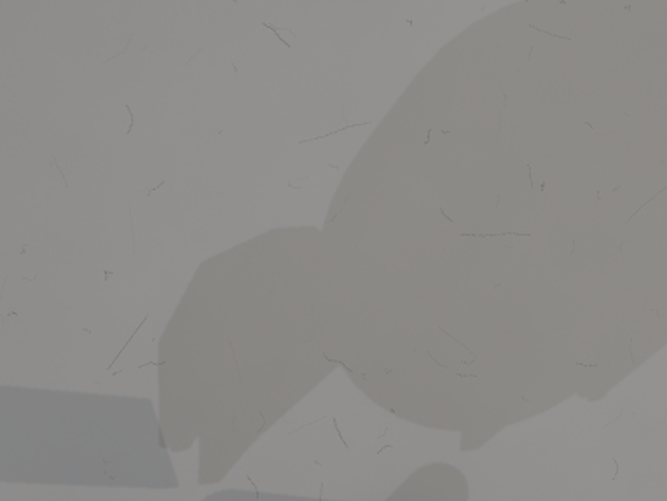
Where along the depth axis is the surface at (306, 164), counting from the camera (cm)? 13.6 centimeters.
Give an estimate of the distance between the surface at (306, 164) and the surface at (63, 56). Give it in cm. 6 centimeters.
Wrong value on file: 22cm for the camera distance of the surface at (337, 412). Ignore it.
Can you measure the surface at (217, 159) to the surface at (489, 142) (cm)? 6.8 centimeters.
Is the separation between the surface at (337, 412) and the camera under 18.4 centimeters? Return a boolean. True
